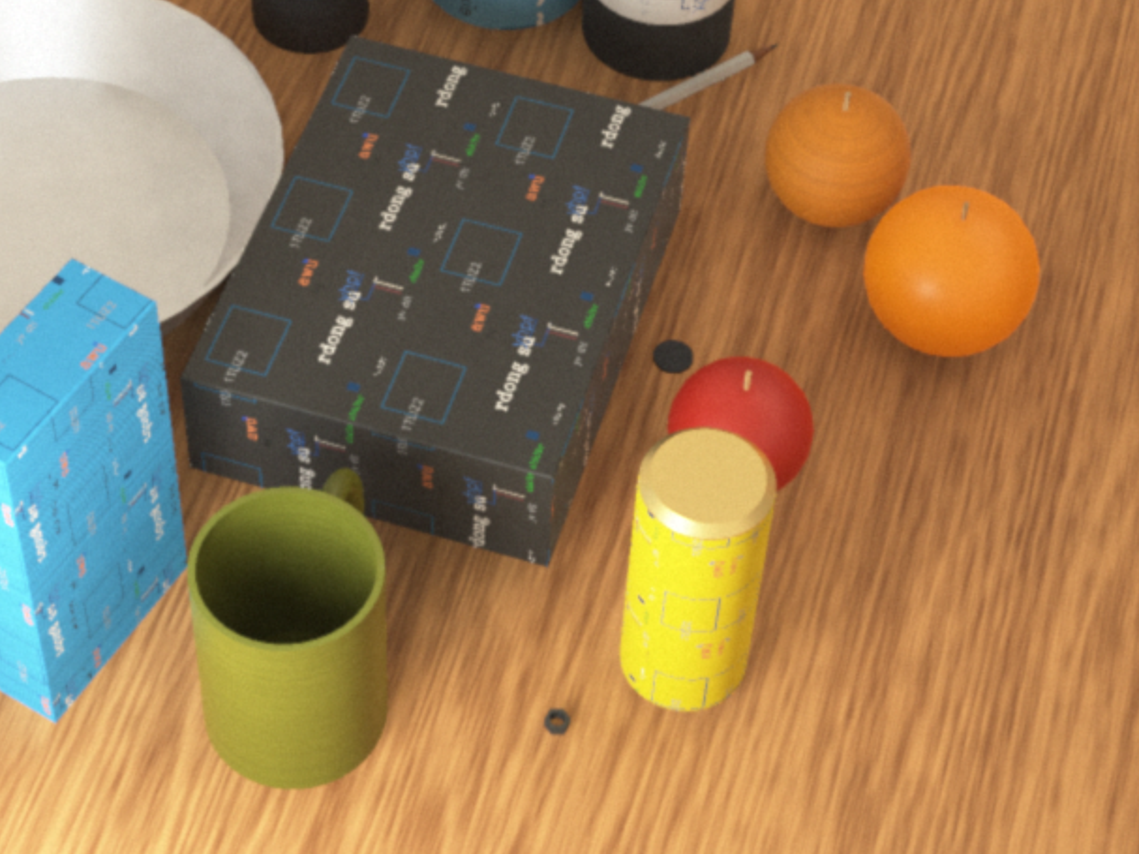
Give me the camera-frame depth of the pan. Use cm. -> 133.8 cm
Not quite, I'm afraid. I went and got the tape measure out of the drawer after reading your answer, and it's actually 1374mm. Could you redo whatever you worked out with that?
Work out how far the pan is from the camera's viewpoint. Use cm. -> 137.4 cm
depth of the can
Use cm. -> 108.3 cm
